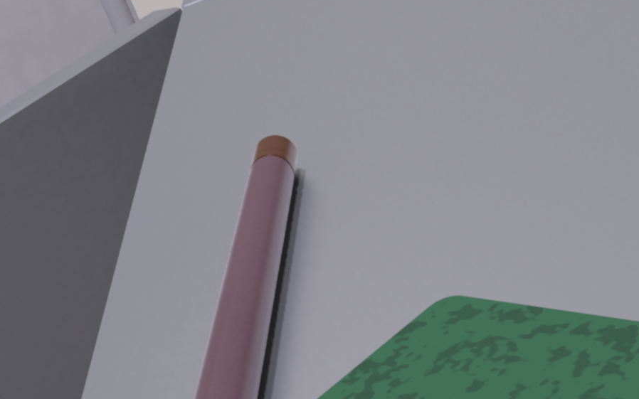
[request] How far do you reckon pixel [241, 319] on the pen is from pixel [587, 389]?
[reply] About 91 mm.
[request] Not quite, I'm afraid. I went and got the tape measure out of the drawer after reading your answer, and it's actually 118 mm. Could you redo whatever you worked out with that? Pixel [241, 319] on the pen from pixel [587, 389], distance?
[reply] 118 mm.
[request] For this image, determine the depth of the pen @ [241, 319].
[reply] About 288 mm.
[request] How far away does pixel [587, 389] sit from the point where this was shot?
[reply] About 180 mm.
